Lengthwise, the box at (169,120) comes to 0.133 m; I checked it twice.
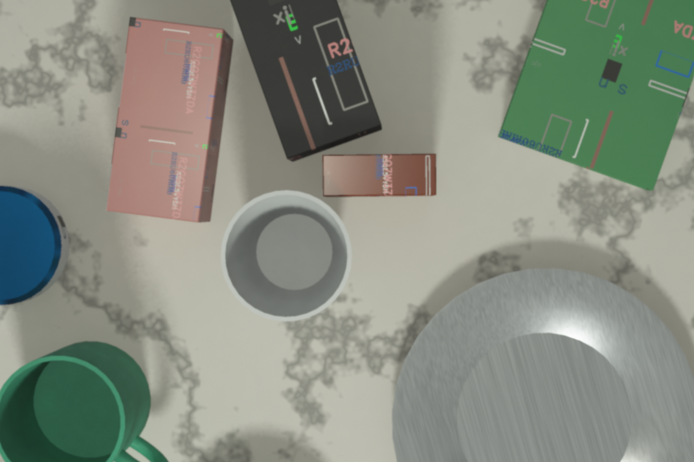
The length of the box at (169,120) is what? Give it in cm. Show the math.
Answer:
Physical size ≈ 13.3 cm (from the question)
Answer: 13.3 cm
